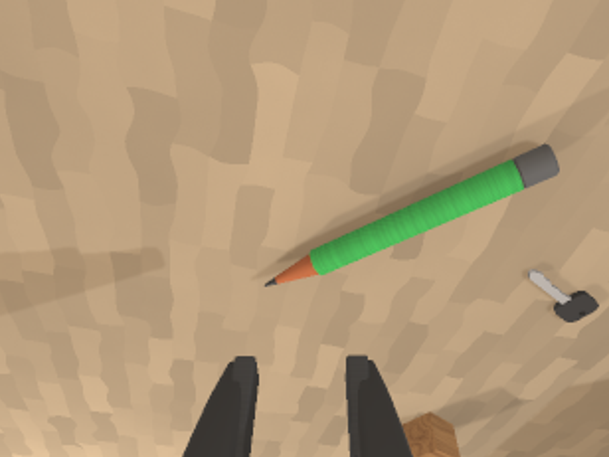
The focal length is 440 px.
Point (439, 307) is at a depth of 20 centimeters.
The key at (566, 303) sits 19 centimeters from the camera.
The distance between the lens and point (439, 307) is 20 centimeters.
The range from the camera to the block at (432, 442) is 24 centimeters.
